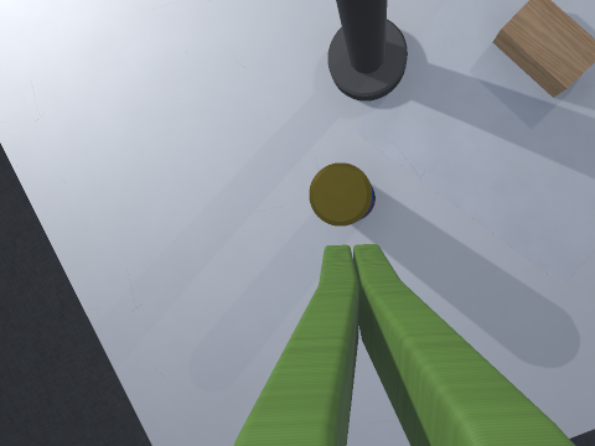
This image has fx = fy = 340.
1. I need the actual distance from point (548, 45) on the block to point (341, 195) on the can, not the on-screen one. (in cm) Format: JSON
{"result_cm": 27.3}
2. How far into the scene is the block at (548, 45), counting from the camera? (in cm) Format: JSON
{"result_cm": 32.4}
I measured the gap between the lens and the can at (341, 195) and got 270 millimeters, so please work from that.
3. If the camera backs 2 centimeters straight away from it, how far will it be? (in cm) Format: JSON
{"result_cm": 29}
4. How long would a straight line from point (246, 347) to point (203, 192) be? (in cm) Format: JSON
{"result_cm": 20}
